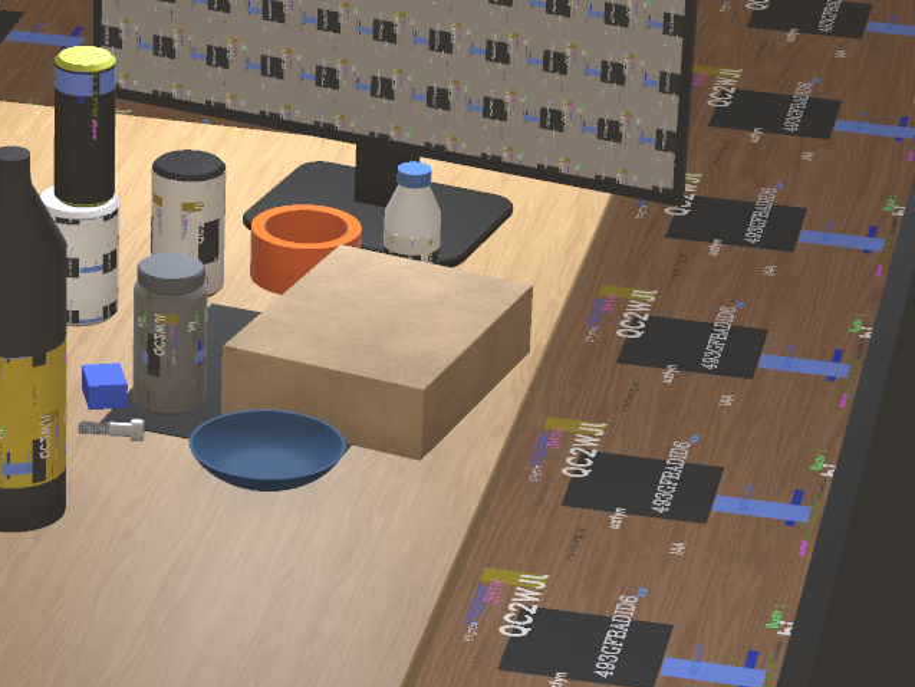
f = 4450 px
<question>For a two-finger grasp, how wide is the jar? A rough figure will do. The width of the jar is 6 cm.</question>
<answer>6 cm.</answer>
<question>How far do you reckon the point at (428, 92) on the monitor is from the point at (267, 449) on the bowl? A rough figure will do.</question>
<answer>51 cm.</answer>
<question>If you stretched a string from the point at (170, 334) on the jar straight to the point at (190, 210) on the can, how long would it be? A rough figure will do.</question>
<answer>24 cm.</answer>
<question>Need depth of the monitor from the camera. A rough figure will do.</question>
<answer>406 cm.</answer>
